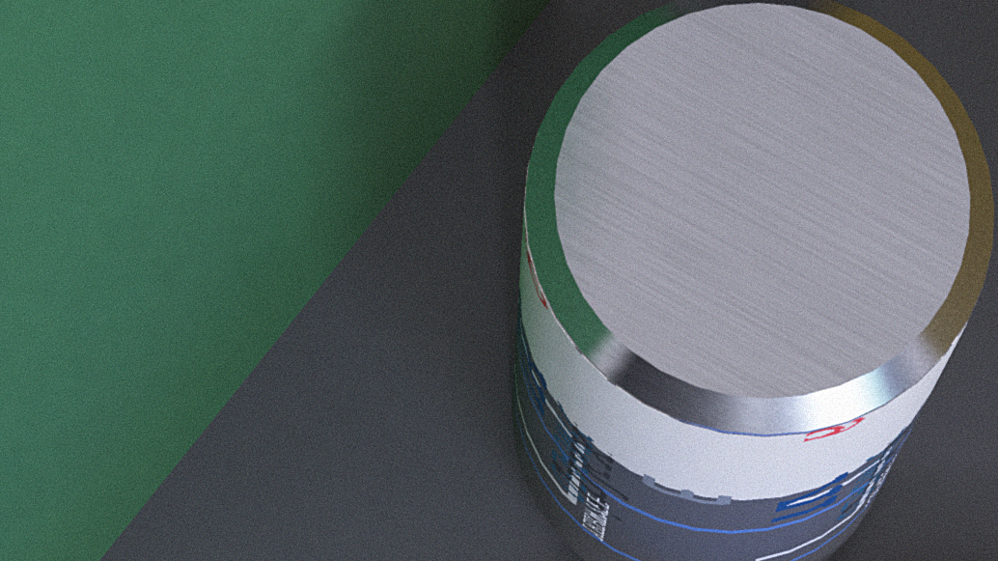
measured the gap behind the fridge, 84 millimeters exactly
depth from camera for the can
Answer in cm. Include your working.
Real size ≈ 6.5 cm
Edge pixels: (525, 190), (930, 392)
Apparent size = √((930 − 525)² + (392 − 190)²) = 453 px
Focal length ≈ 3240 px
Depth = focal length × real size / apparent size = 3240 × 6.5 / 453 = 46.5 cm
